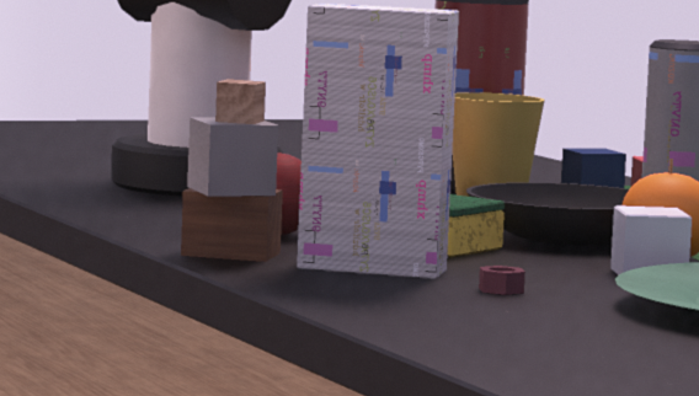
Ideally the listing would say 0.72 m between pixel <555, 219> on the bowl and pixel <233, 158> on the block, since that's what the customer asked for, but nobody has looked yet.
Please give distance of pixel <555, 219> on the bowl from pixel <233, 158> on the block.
0.25 m.

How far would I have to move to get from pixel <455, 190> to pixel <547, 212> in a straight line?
0.27 m.

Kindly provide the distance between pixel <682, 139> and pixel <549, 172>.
0.32 m.

